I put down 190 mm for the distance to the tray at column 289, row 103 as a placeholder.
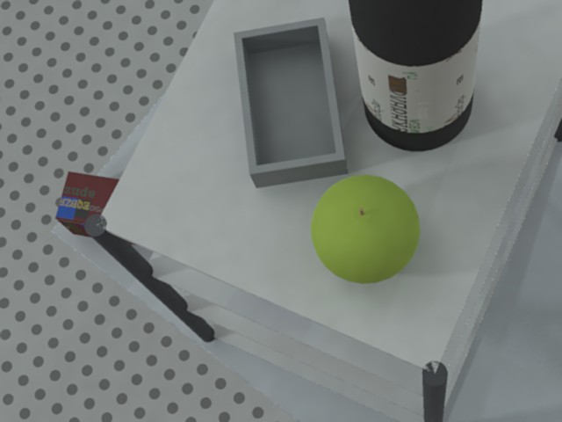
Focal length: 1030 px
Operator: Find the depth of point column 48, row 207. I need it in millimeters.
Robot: 2264 mm.
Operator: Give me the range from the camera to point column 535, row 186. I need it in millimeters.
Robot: 1273 mm.
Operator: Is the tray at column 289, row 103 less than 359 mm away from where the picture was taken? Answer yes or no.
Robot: No.
